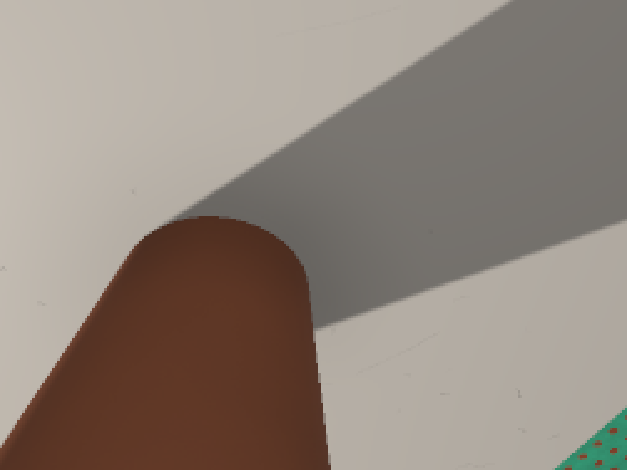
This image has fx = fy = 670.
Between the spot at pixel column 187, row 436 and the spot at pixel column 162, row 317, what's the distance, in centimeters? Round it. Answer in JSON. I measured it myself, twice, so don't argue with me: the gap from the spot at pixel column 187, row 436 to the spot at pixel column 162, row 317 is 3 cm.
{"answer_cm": 3}
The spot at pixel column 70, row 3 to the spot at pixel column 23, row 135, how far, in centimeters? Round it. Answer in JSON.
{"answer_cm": 3}
